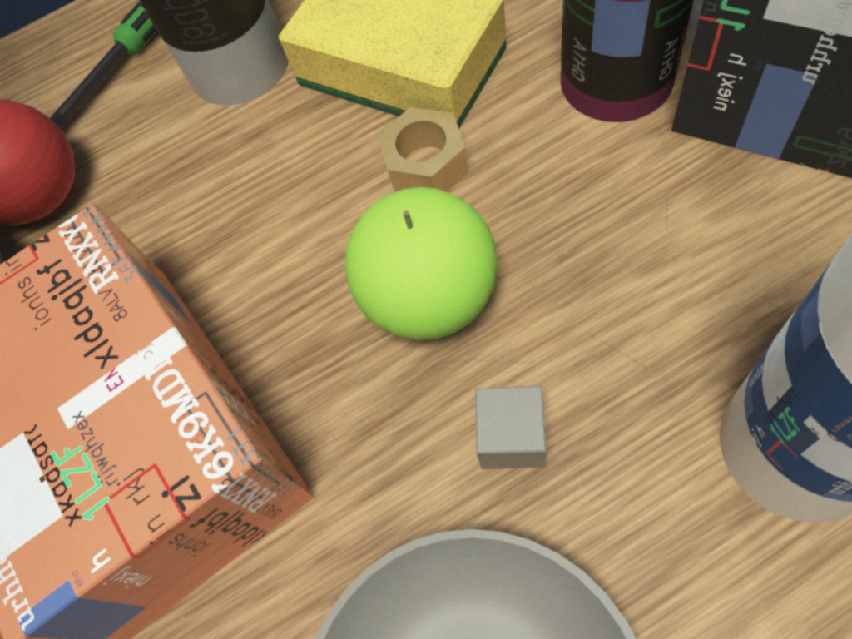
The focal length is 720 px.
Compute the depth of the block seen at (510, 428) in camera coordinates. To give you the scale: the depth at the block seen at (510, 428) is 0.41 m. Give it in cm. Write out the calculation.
Distance: about 41.0 cm (given)
So the depth is 41.0 cm.
